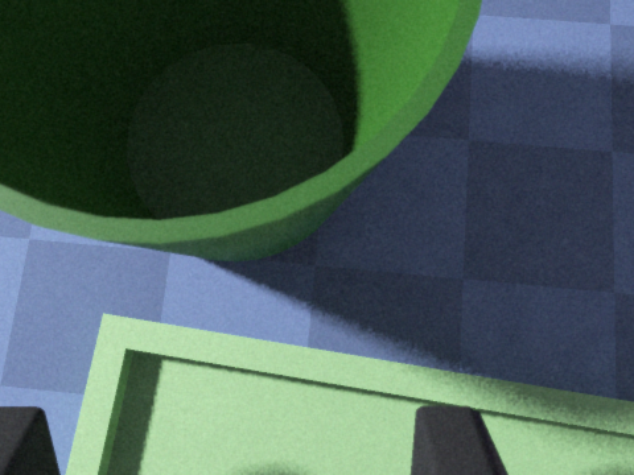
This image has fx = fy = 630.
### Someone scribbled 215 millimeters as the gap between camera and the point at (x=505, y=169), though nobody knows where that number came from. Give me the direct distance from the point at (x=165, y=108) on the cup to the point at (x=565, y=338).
Straight line: 119 millimeters.

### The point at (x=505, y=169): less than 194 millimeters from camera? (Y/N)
Y

